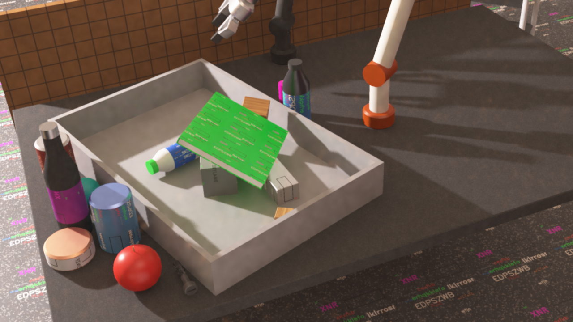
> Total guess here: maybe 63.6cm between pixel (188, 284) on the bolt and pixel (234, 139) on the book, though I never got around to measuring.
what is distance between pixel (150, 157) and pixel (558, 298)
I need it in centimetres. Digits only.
122.1
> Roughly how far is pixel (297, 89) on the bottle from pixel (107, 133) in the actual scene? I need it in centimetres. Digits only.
44.2
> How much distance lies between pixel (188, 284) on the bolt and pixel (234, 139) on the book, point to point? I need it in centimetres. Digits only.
29.3
